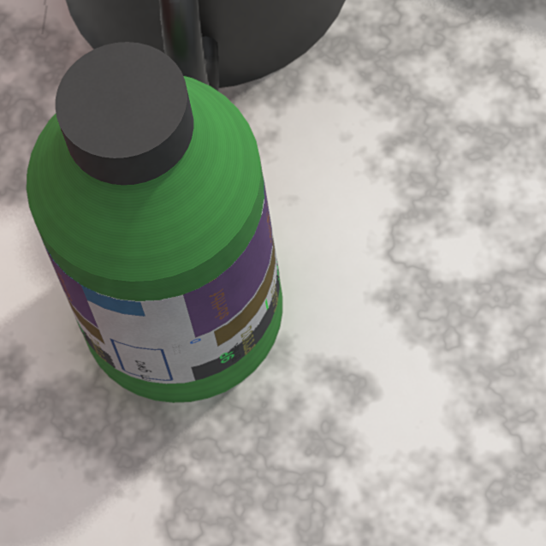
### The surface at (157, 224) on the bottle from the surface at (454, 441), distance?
5 in

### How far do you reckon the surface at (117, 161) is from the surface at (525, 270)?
6 in

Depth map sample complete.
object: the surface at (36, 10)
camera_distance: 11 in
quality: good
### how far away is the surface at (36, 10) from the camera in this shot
11 in

